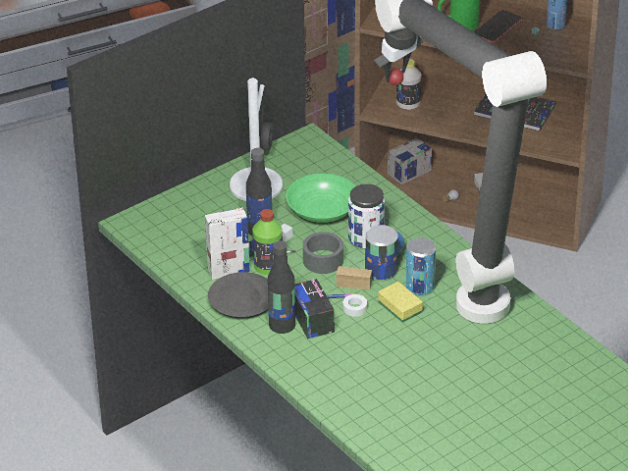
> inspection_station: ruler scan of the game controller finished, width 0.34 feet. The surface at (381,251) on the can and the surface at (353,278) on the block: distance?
0.3 feet
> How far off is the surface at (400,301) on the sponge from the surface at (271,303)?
1 foot
